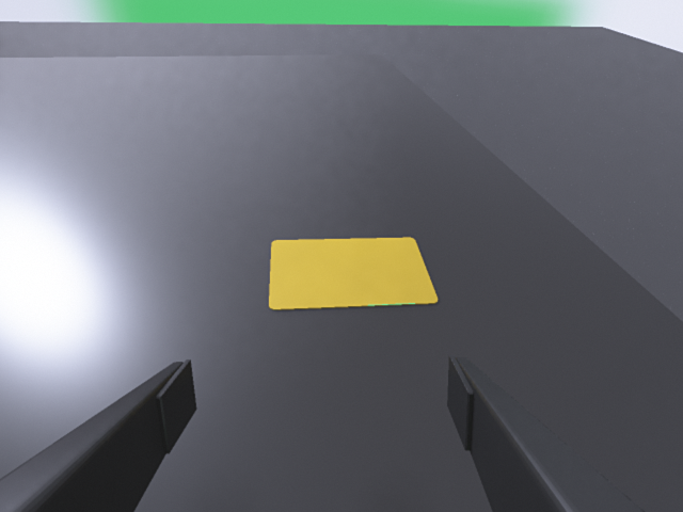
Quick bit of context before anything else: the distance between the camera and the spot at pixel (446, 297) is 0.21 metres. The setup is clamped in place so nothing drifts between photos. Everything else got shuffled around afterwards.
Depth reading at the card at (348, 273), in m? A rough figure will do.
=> 0.22
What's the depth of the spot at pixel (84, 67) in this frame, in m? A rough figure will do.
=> 0.45
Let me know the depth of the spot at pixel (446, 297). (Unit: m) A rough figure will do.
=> 0.21
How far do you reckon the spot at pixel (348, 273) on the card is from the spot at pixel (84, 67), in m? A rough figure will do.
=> 0.43
